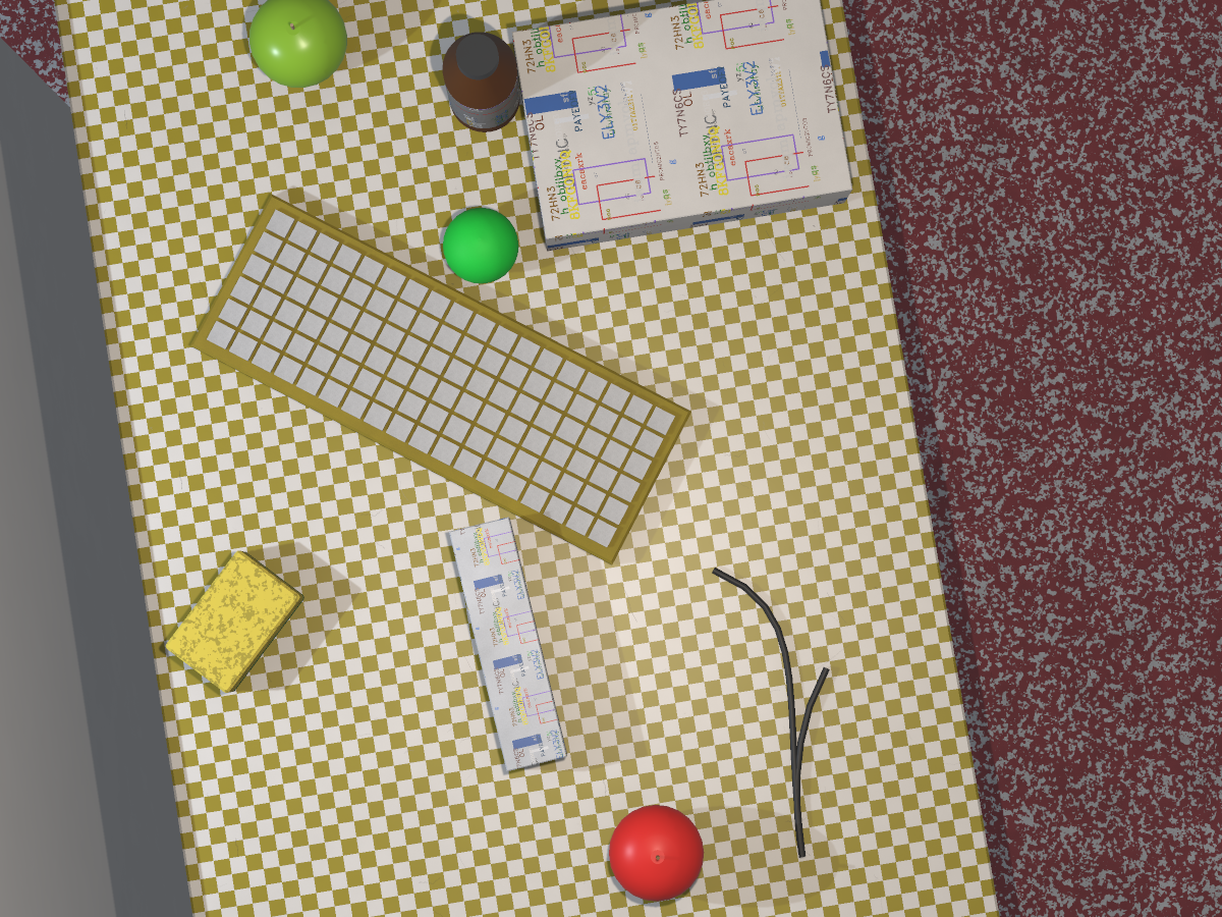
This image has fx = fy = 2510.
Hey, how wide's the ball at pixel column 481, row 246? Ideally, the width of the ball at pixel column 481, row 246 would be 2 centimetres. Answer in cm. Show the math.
Depth ≈ 186.3 cm
Edges: (443, 246), (517, 246)
Apparent size = 517 - 443 = 74 px
Real size = depth · apparent size / focal length = 186.3 · 74 / 2510 = 5.5 cm
